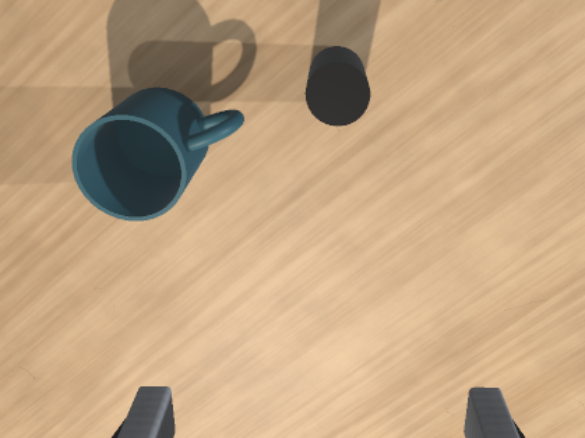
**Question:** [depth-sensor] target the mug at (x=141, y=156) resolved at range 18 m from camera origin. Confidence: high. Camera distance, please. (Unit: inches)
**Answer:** About 17.8 inches, going by the photo. Is 18 m a typo?

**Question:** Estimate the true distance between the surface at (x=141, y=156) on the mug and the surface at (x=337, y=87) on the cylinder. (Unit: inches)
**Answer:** 6.8 inches

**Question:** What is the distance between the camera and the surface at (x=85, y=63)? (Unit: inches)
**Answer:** 16.9 inches

